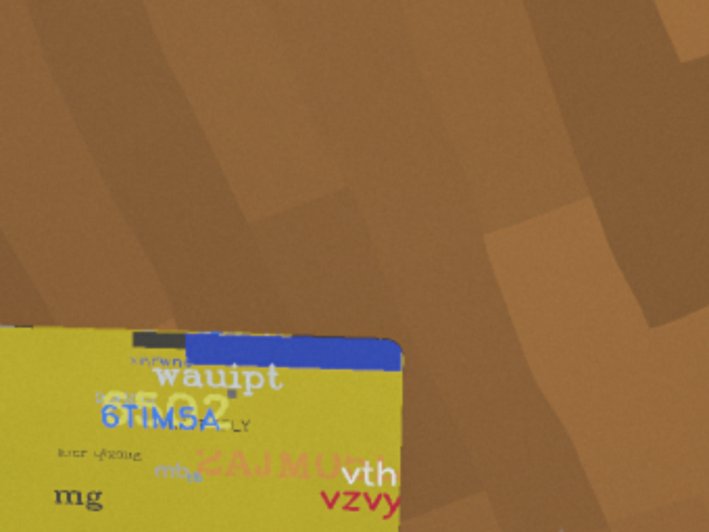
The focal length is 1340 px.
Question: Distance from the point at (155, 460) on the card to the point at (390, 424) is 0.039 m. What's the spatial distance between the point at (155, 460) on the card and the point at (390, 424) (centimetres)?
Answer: 3.9 cm

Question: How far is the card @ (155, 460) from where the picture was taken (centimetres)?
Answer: 22.1 cm

